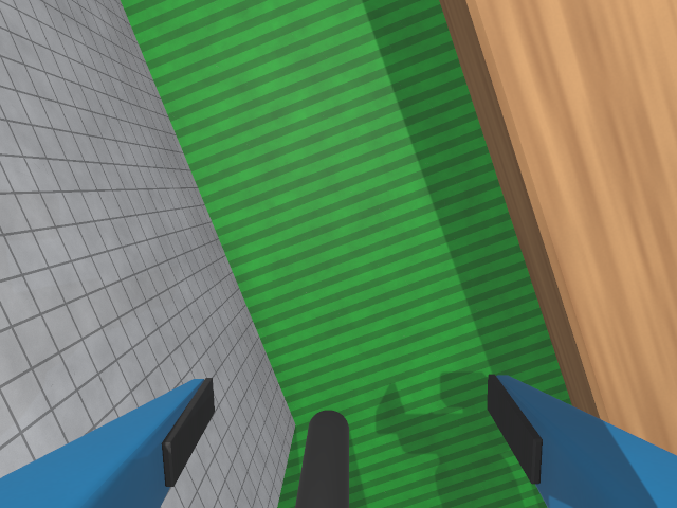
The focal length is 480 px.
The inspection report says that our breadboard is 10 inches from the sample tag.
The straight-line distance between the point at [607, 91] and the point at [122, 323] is 21 inches.
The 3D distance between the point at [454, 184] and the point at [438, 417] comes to 20 inches.
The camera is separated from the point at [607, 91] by 6 inches.
